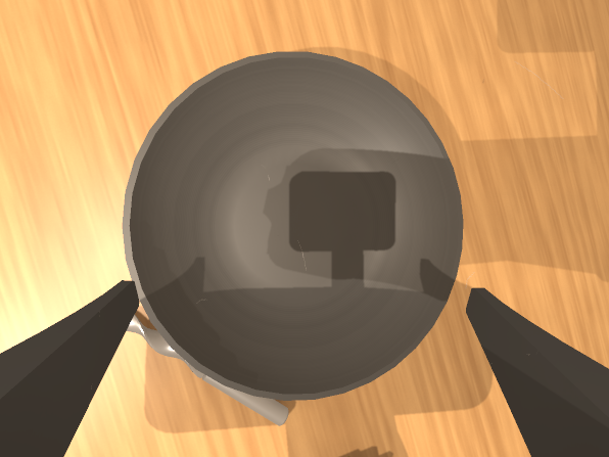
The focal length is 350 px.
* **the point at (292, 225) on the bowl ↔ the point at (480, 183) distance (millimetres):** 133
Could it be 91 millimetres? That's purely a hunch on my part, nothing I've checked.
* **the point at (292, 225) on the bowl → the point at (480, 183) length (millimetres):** 133
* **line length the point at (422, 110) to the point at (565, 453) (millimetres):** 200
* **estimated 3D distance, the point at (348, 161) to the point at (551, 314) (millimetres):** 182
